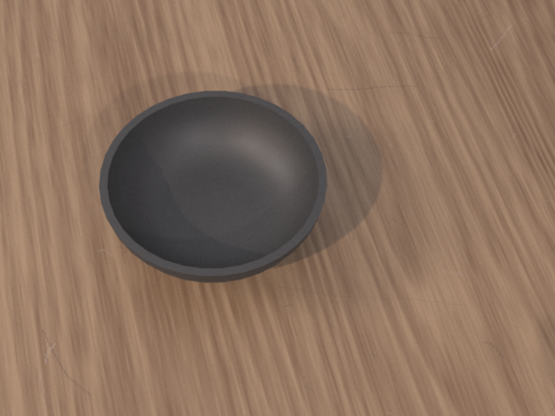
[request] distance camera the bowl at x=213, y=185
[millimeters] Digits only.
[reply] 390
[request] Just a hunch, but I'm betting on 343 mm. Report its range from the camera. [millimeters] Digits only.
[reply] 390
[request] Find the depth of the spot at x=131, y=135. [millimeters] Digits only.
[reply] 380
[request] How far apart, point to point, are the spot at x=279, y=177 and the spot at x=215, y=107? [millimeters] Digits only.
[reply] 37
